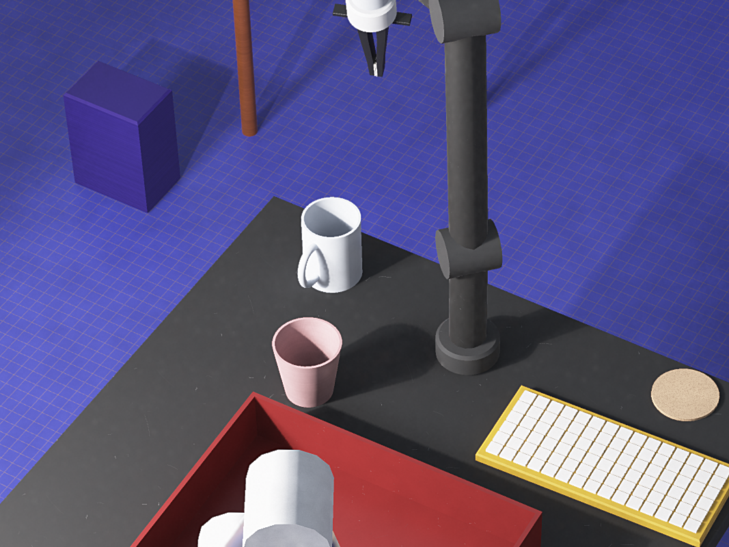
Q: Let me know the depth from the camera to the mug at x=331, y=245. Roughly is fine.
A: 347 cm
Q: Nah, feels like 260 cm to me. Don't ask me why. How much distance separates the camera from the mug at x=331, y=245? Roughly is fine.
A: 347 cm
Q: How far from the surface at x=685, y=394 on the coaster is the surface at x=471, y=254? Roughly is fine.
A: 34 cm
